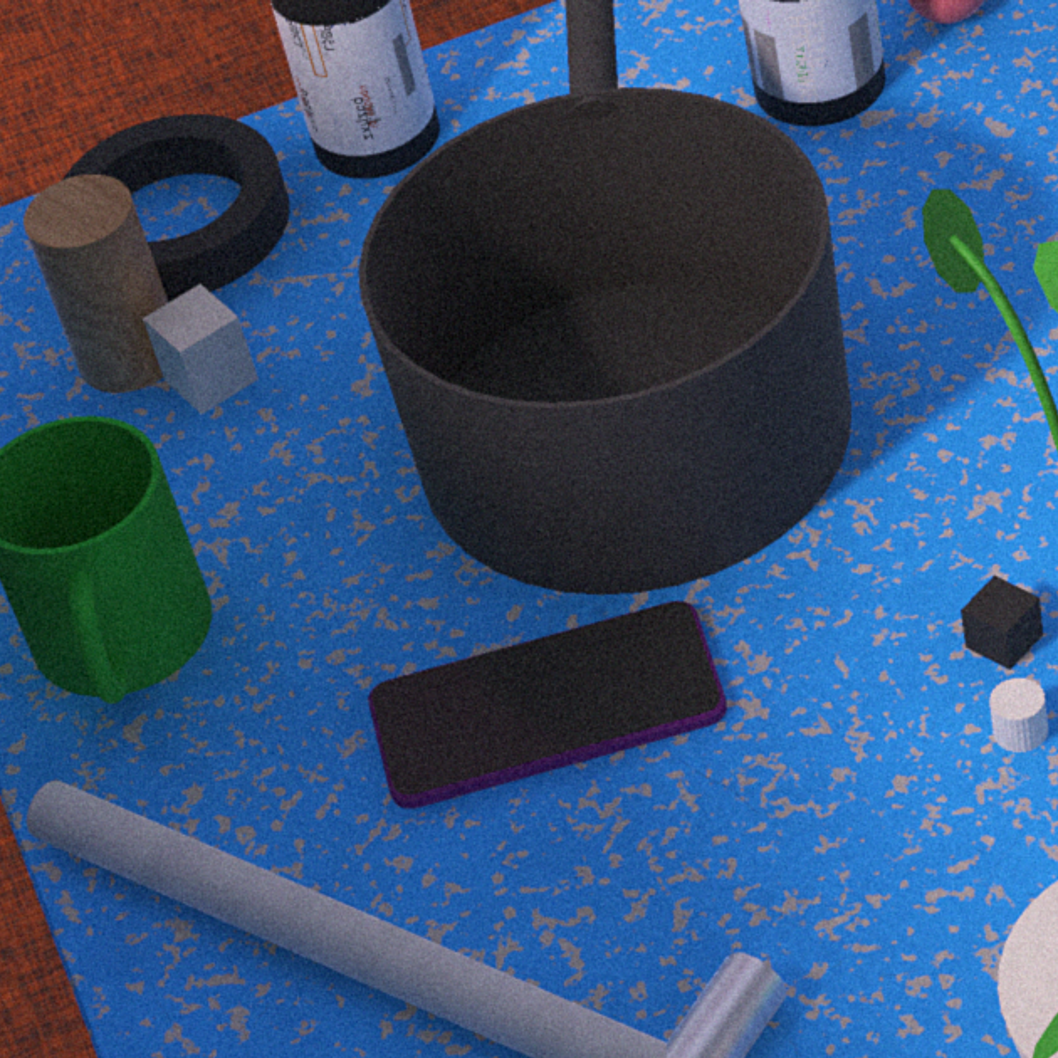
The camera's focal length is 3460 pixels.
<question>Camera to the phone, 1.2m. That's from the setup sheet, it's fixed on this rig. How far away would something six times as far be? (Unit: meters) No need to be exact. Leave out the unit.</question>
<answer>7.2</answer>
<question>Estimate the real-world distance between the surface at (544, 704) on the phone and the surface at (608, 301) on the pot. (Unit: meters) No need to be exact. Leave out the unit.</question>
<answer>0.2</answer>
